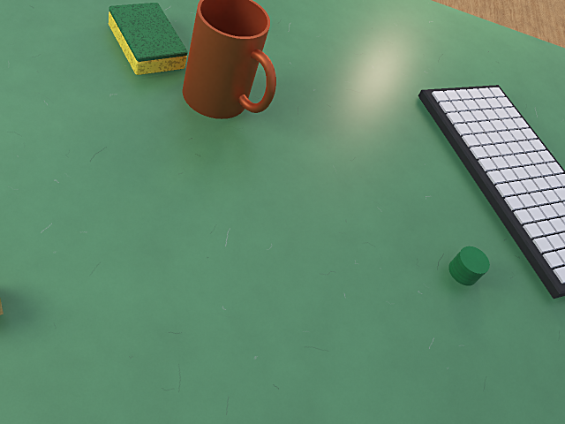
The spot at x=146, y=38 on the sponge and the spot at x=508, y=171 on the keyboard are 44 cm apart.
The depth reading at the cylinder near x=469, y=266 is 58.4 cm.
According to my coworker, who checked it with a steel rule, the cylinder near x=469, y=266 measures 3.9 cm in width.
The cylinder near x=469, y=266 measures 3.9 cm across.
